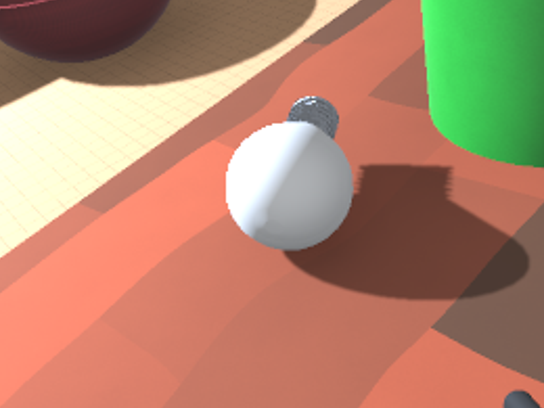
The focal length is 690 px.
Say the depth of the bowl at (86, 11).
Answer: It's 32.1 cm away.
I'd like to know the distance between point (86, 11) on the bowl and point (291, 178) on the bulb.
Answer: About 18.6 cm apart.
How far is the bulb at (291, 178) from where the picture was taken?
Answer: I'd estimate 18.3 cm.
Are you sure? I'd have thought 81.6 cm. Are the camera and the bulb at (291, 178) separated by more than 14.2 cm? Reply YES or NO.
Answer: YES
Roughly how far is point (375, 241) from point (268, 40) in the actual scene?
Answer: approx 16.5 cm
